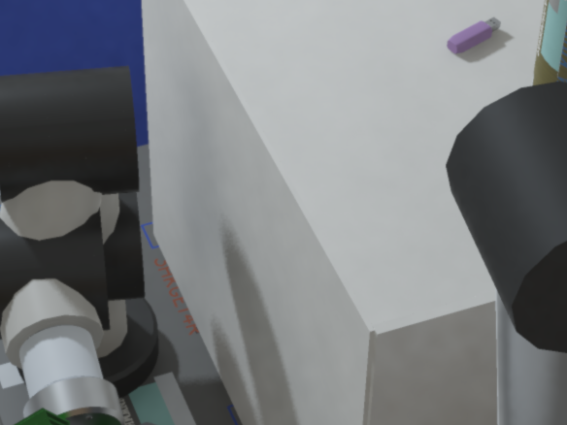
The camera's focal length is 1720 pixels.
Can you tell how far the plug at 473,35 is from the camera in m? 1.337 m.
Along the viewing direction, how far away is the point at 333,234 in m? 1.197 m.
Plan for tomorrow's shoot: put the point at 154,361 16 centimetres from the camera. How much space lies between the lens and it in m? 1.603 m.
